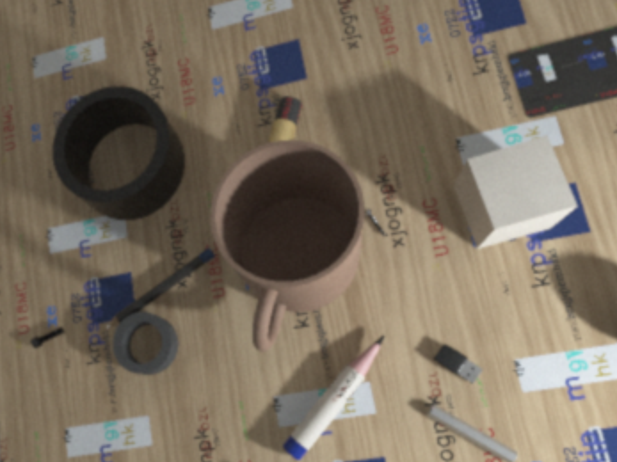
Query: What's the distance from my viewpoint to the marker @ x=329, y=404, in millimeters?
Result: 411mm
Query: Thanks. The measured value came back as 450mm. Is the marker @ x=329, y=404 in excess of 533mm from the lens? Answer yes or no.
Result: No
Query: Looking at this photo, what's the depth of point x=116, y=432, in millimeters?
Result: 467mm
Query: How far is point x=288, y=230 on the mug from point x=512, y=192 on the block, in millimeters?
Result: 169mm
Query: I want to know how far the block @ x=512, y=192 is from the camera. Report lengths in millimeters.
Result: 449mm
